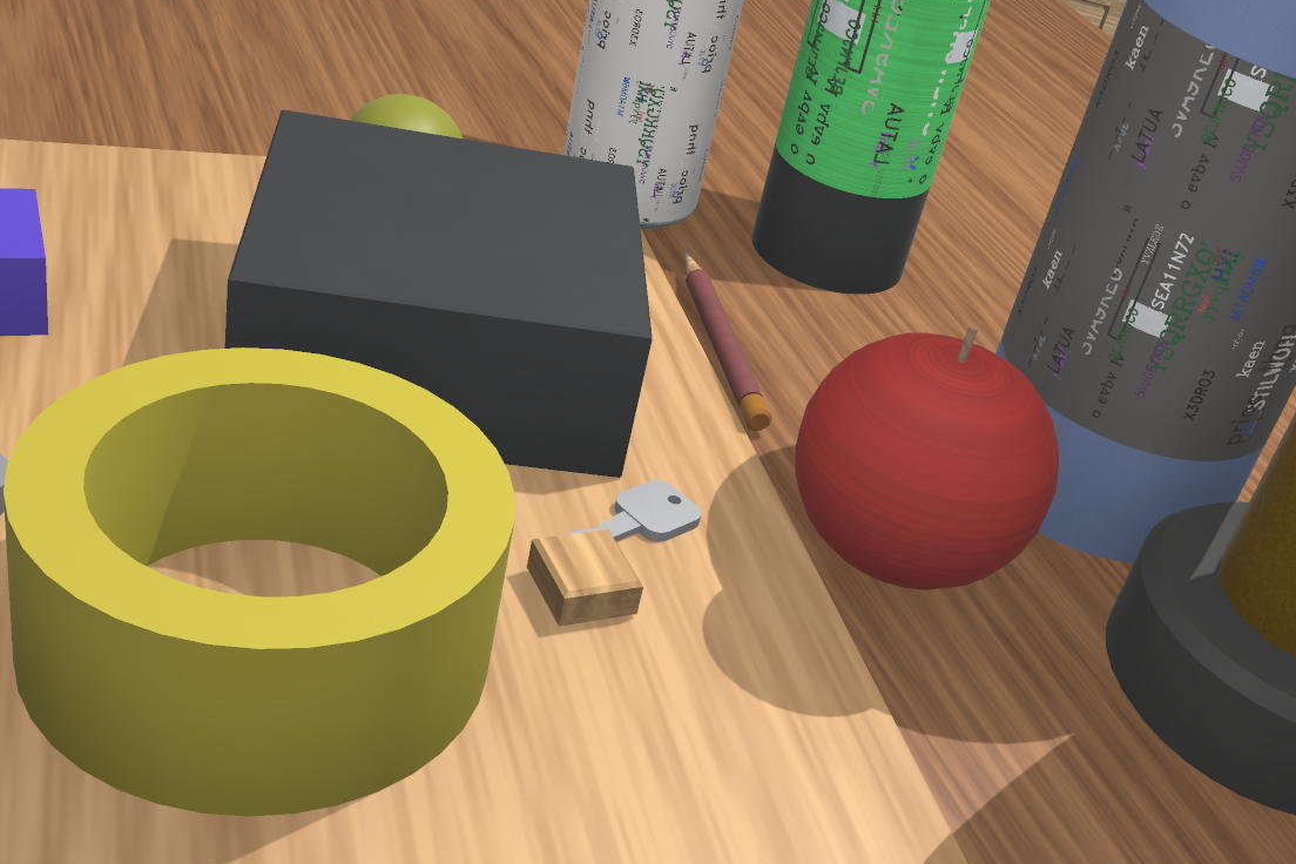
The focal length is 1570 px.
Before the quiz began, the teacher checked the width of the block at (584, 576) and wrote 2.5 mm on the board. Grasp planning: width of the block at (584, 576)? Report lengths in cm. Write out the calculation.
2.5 mm can't be right, so I'll go by the picture.
Depth ≈ 40.2 cm
Opposite edges: (536, 584), (632, 569)
Apparent span = sqrt((632 - 536)^2 + (584 - 569)^2) = 97 px
True span = depth * apparent span / focal length = 40.2 * 97 / 1570 = 2.5 cm
